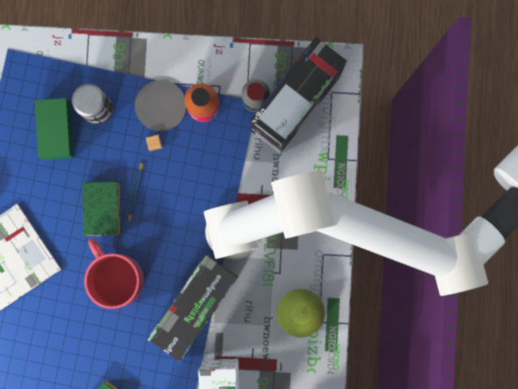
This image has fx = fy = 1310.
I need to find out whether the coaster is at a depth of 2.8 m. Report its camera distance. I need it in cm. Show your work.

Physical span ≈ 8.7 cm
Edges: (135, 105), (185, 105)
Span in pixels = 185 - 135 = 50 px
Distance = focal length × physical span / span in pixels = 1310 × 8.7 / 50 = 227.9 cm
